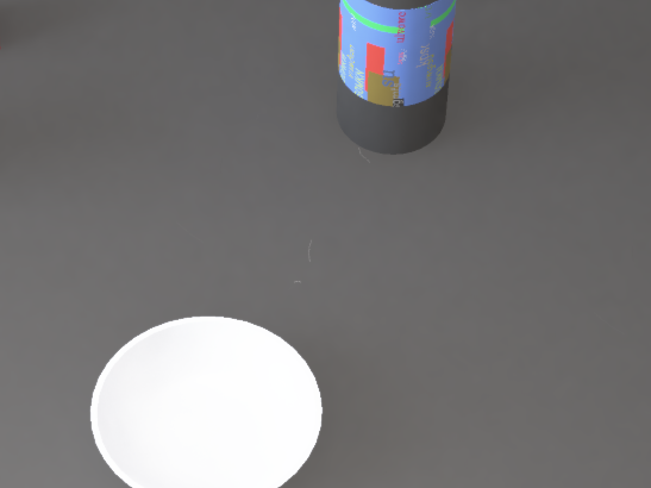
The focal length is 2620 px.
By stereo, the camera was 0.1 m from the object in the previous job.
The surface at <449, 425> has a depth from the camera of 1.3 m.
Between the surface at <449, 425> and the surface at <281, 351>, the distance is 0.1 m.
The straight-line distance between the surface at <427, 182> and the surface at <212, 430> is 0.2 m.
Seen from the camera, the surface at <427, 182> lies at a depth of 1.4 m.
